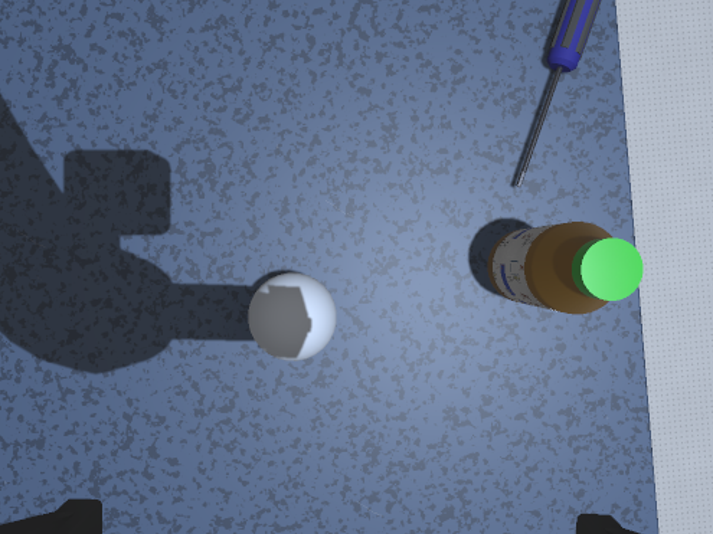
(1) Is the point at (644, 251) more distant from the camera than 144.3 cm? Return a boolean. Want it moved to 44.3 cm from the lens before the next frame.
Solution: False
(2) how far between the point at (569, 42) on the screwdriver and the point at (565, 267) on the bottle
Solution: 18.3 cm
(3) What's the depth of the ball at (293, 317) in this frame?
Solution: 42.3 cm
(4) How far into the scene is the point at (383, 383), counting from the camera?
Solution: 48.3 cm
